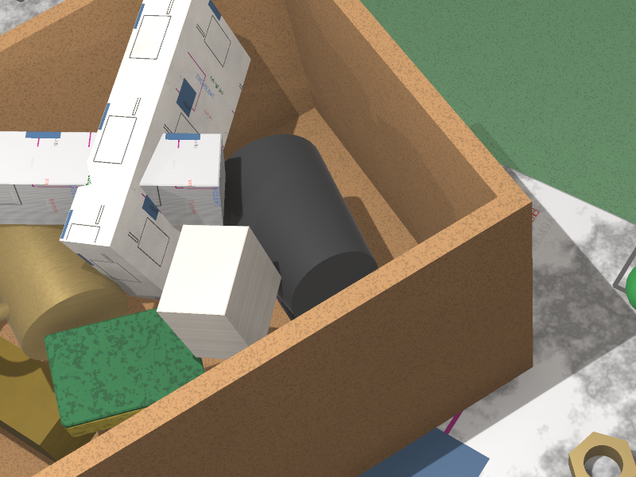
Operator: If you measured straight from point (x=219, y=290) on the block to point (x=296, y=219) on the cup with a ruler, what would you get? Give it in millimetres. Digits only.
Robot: 91
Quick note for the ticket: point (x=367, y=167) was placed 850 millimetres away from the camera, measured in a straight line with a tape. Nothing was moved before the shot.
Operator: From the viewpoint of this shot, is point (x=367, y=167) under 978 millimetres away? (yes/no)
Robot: Yes.
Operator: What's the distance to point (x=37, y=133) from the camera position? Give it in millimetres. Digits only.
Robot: 671
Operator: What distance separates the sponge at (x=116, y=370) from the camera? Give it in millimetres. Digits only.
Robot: 672
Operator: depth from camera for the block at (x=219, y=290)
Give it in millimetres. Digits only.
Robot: 610
